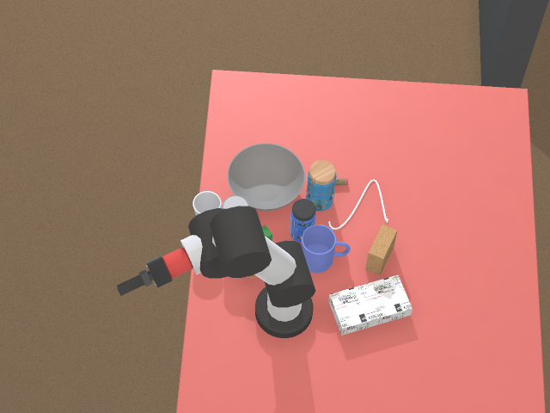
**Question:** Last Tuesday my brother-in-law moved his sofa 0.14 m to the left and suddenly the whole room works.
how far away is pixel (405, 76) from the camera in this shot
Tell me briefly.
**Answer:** Roughly 4.22 m.

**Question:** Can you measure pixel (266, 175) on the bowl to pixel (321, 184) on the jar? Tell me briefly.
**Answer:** Approximately 0.21 m.

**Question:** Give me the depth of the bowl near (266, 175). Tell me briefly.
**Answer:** The bowl near (266, 175) sits about 3.12 m away.

